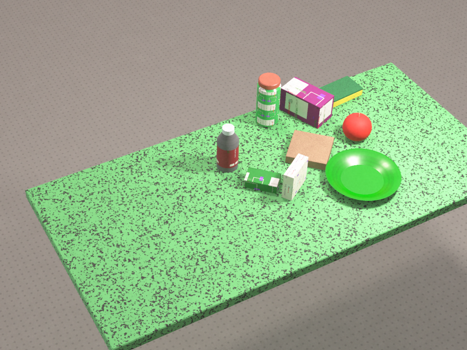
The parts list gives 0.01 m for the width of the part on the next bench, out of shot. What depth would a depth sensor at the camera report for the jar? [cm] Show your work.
Physical span ≈ 6.1 cm
Edge pixels: (256, 98), (279, 100)
Span in the image = sqrt((279 - 256)^2 + (100 - 98)^2) = 23 px
Focal length ≈ 860 px
Depth = focal length * physical span / span in the image = 860 * 6.1 / 23 = 228.1 cm
